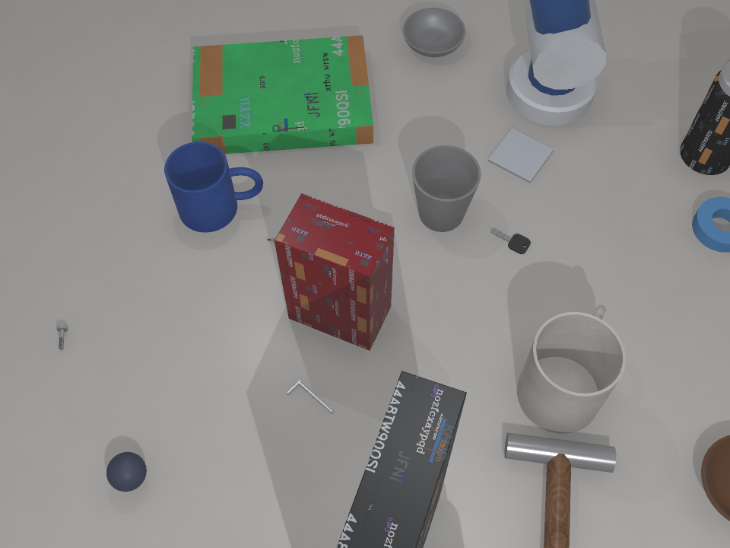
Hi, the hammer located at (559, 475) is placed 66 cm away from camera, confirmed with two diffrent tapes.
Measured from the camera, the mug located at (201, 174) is 80 cm away.
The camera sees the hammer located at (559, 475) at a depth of 66 cm.
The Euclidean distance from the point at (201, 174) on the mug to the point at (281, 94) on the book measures 11 cm.
